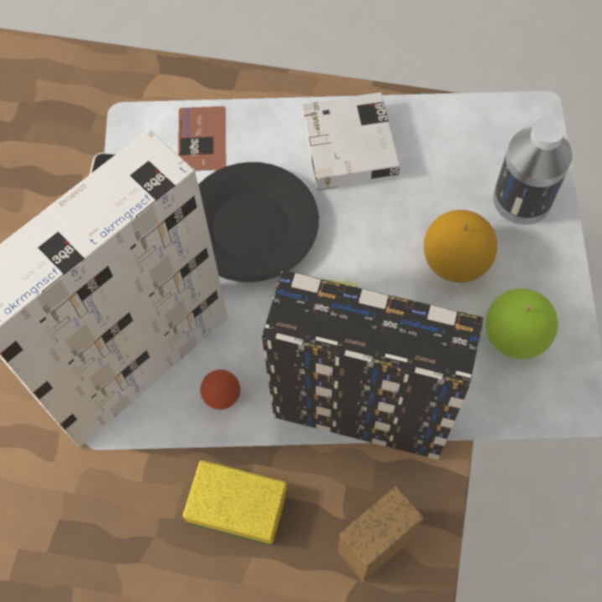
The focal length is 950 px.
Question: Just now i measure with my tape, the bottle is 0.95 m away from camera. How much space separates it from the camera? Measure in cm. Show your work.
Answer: Depth = 95.0 cm, as given
There's nothing to calculate: the depth is 95.0 cm.
